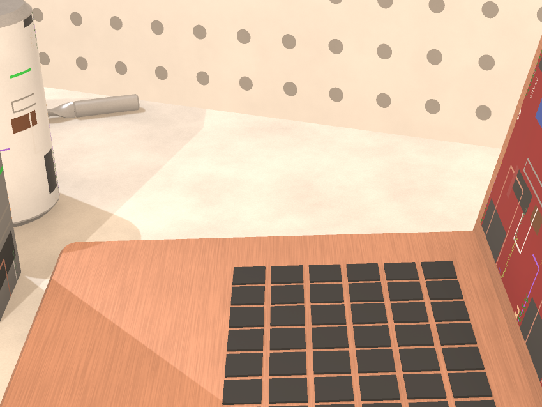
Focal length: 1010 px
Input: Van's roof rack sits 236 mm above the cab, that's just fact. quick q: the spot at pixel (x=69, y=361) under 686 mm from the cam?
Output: yes
